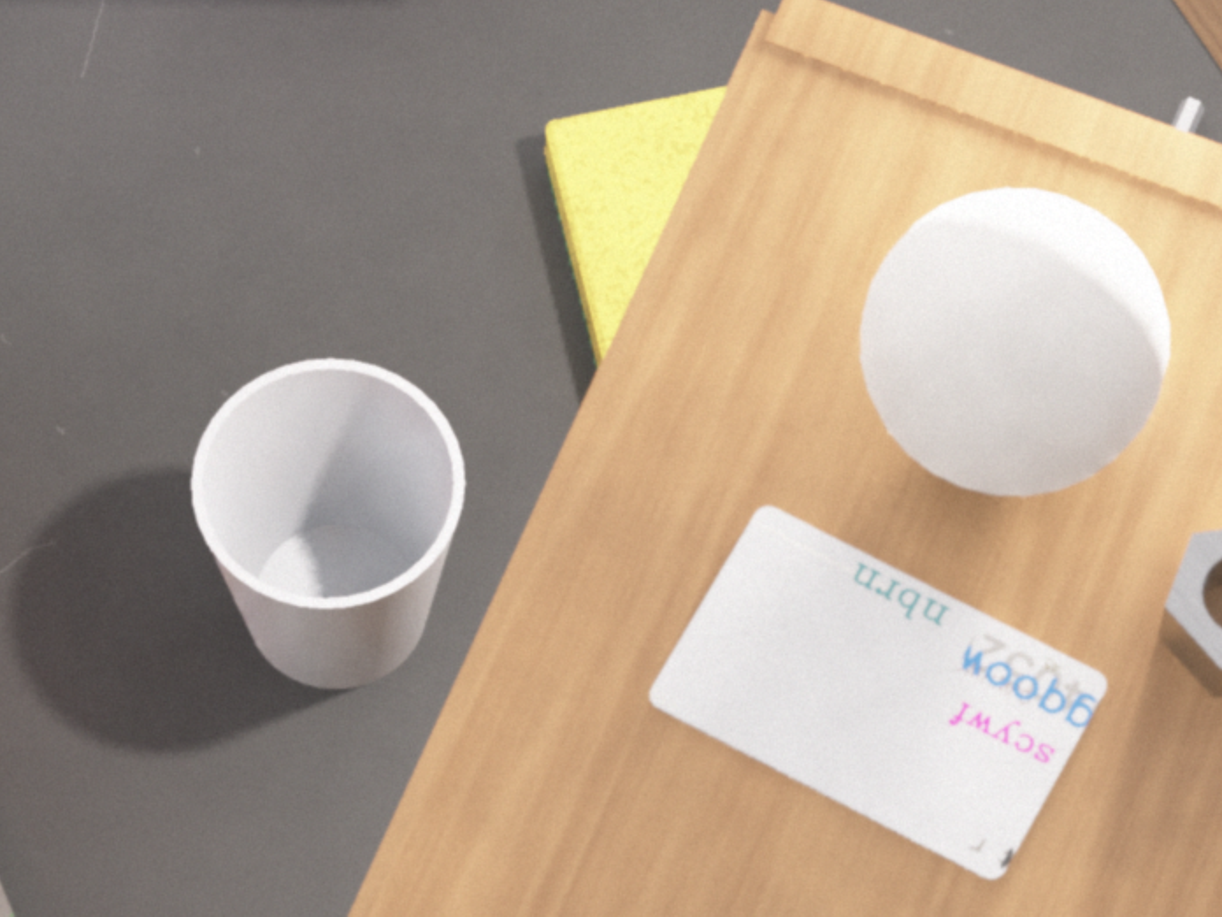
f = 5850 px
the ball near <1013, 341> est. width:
7 centimetres.
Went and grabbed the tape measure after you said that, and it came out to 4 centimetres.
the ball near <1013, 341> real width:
4 centimetres.
